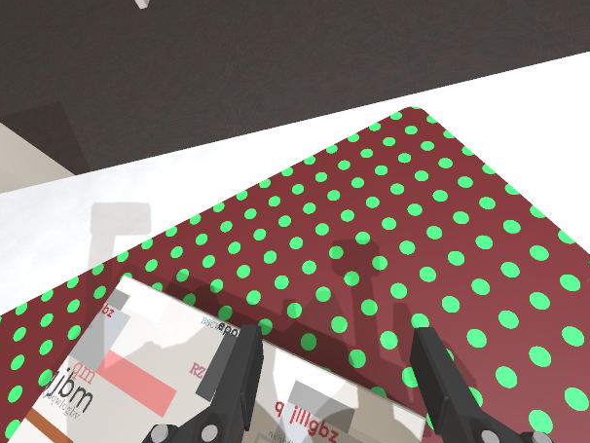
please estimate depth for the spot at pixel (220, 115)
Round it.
around 148 centimeters
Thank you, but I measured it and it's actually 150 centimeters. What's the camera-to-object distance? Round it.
150 centimeters
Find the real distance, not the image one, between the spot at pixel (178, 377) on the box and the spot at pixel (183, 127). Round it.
around 155 centimeters
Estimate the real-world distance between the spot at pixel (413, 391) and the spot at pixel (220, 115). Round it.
around 153 centimeters
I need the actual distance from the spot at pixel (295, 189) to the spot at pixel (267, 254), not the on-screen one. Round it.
around 7 centimeters
